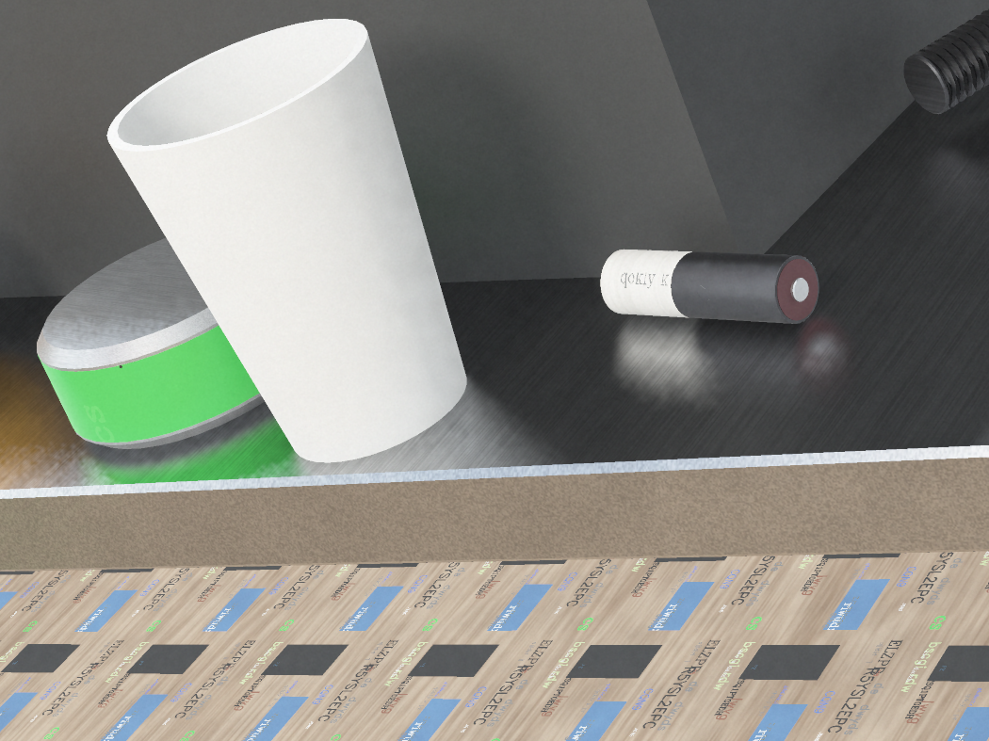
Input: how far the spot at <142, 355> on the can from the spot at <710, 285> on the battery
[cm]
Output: 17.3 centimeters
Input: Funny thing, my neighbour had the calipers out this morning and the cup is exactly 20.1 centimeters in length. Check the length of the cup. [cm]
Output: 20.1 centimeters
